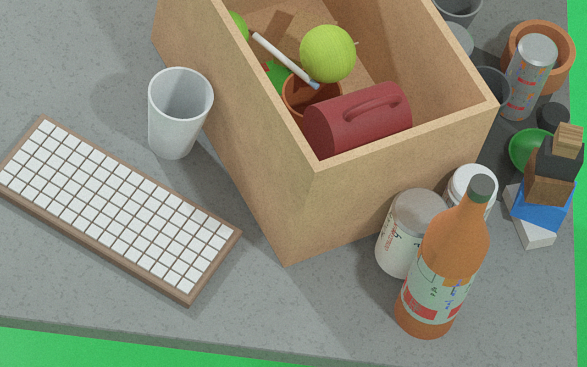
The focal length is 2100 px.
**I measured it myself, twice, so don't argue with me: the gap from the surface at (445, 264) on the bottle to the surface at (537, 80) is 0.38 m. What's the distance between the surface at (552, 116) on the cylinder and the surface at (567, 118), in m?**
Straight line: 0.02 m.

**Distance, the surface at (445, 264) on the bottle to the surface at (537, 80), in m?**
It comes to 0.38 m.

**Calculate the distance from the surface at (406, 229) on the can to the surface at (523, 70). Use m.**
It comes to 0.3 m.

